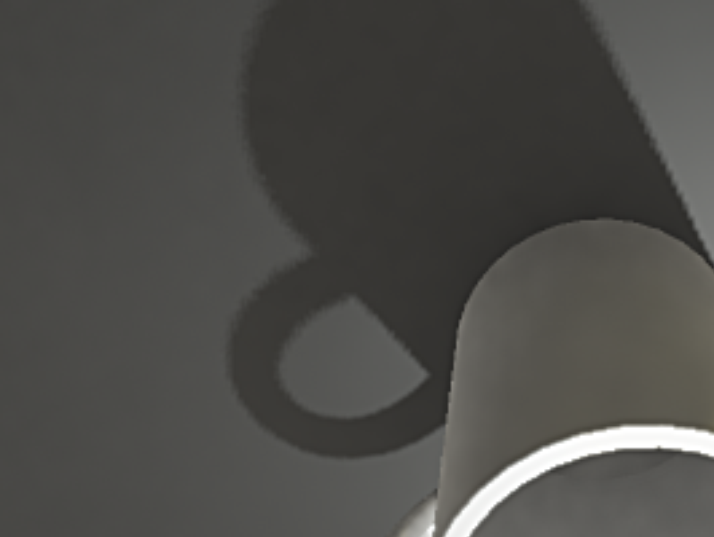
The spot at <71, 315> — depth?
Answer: Roughly 295 mm from the viewpoint.
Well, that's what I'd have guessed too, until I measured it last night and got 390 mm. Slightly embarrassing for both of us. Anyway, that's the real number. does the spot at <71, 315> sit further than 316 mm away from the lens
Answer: Yes.
